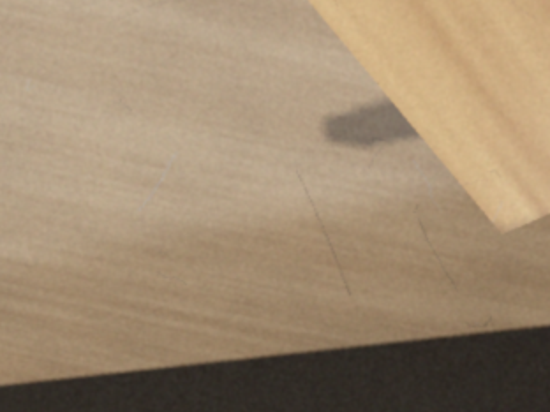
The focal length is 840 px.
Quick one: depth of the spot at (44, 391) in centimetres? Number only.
20.6
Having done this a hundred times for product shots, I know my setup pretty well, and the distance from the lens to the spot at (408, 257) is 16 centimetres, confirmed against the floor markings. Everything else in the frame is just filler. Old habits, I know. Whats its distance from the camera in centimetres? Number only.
16
